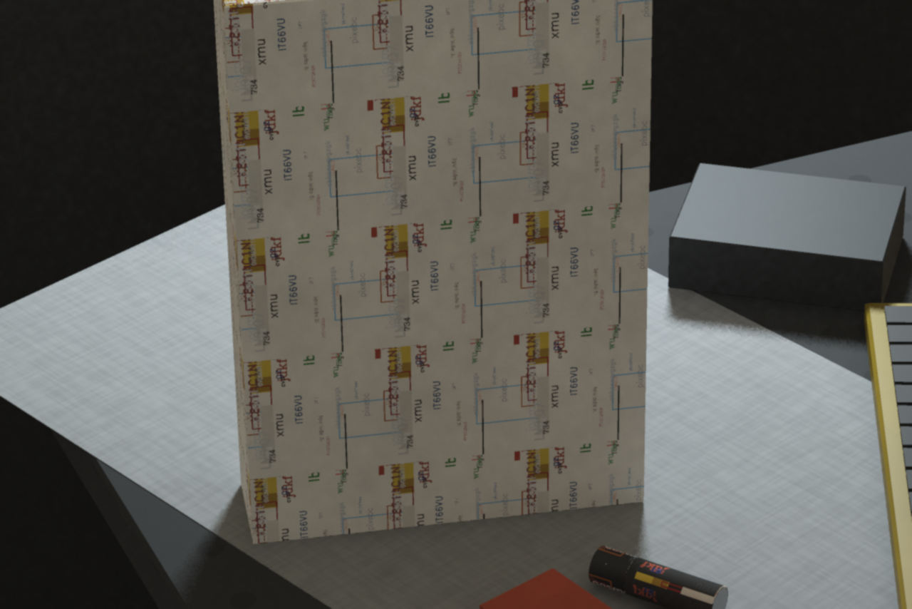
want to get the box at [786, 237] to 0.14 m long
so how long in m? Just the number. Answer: 0.12
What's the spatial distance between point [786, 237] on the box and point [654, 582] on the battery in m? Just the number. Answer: 0.3
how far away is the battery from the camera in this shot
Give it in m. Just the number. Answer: 1.64
